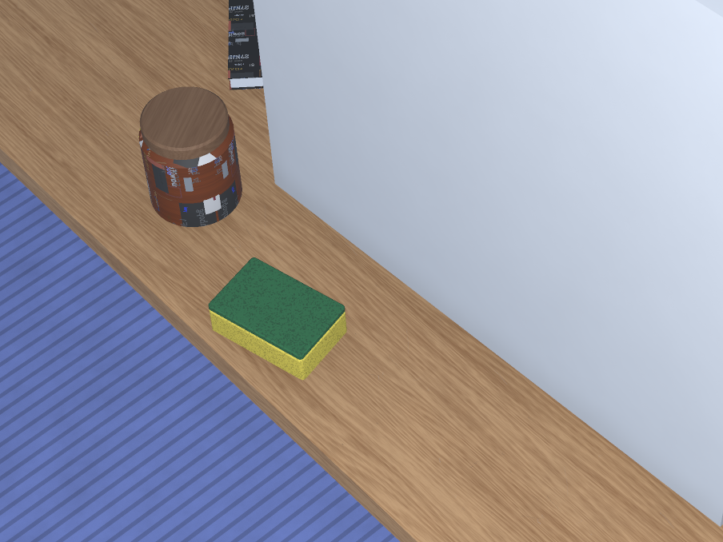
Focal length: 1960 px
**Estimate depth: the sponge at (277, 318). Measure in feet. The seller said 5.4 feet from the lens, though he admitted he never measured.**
5.3 feet

